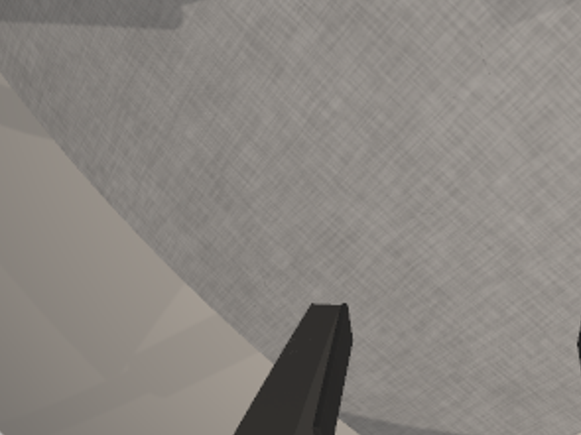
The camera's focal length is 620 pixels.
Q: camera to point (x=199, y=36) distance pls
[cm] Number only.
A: 38.8
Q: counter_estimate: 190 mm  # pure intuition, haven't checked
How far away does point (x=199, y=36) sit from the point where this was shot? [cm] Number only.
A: 38.8
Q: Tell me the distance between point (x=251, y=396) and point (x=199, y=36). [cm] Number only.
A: 173.8
